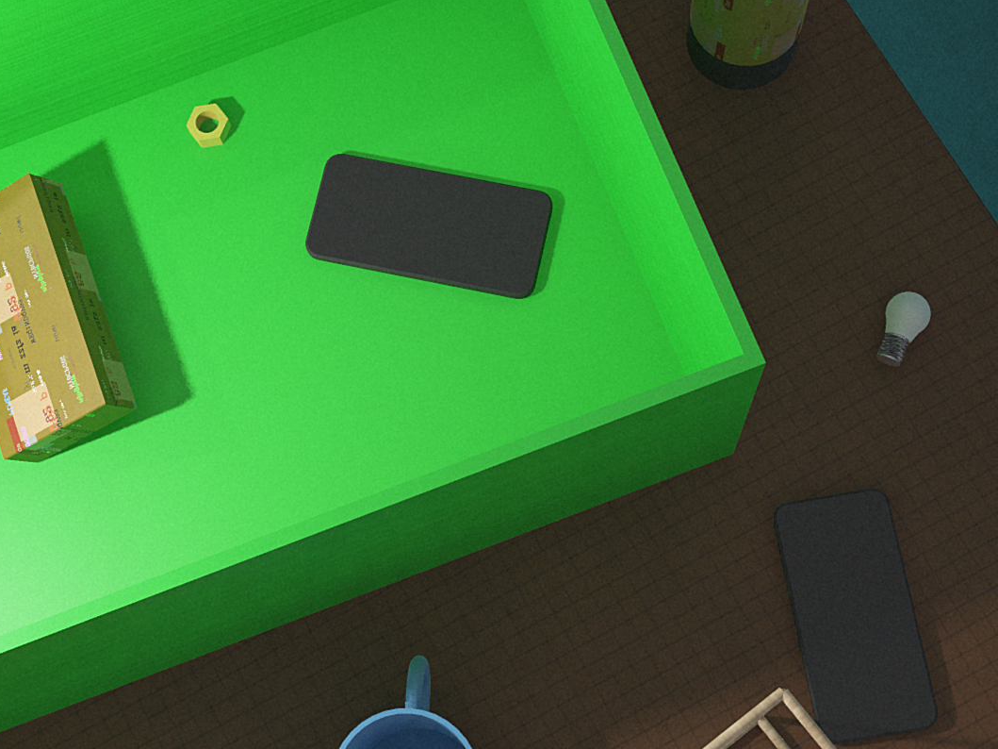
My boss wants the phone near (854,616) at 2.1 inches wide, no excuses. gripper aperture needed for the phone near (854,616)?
Approx. 3 inches.
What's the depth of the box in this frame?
Approx. 49.7 inches.
